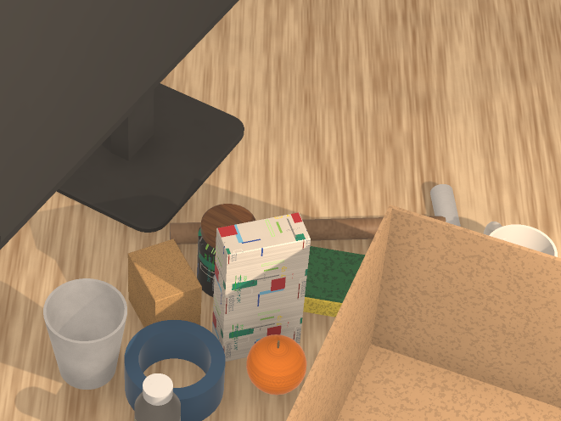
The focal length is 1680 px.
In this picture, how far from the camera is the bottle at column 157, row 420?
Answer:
Roughly 1.67 metres
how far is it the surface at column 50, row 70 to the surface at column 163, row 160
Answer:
Roughly 0.32 metres
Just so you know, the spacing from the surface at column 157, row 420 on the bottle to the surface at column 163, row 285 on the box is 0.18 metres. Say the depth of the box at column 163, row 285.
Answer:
Roughly 1.8 metres
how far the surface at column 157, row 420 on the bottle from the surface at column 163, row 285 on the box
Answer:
0.18 metres
